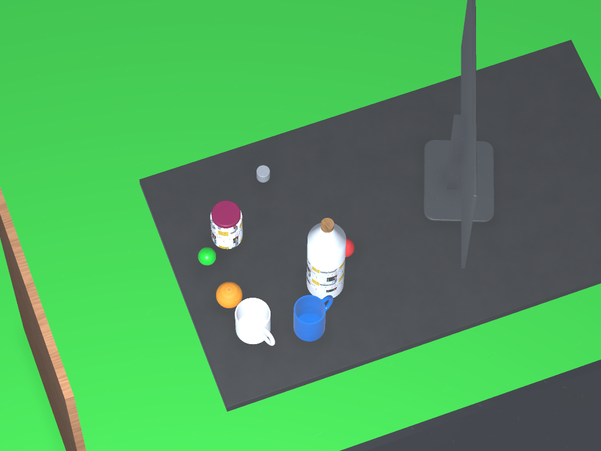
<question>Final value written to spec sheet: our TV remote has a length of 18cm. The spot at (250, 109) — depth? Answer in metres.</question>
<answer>Approx. 6.21 meters</answer>
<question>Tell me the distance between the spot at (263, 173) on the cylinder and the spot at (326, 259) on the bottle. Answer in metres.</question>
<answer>Approx. 0.4 meters</answer>
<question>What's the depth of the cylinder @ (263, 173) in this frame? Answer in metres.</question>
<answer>Approx. 5.38 meters</answer>
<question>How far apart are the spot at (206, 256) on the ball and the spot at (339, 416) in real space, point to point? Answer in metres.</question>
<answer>Approx. 0.76 meters</answer>
